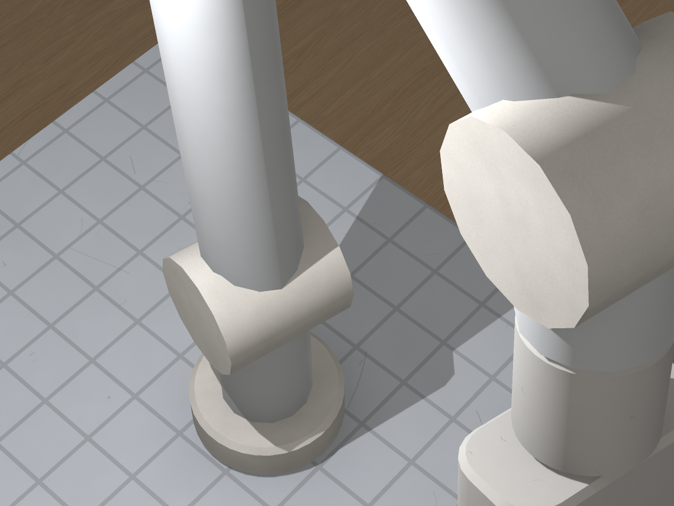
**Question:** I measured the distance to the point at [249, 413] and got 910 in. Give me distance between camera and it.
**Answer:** Roughly 36.9 in. The 910 in figure must have the wrong number or unit.

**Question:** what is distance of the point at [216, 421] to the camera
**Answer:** approximately 37.2 in

